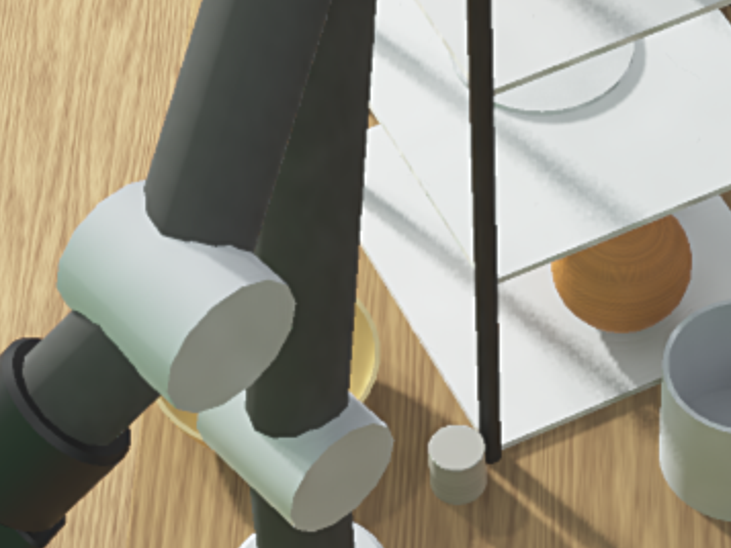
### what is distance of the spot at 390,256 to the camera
About 2.04 m.

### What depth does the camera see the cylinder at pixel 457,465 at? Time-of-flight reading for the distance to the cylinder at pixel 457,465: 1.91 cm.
1.91 cm can't be right. It looks like about 1.91 m.

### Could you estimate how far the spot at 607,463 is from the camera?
About 1.95 m.

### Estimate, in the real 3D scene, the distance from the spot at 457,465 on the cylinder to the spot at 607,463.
About 0.09 m.

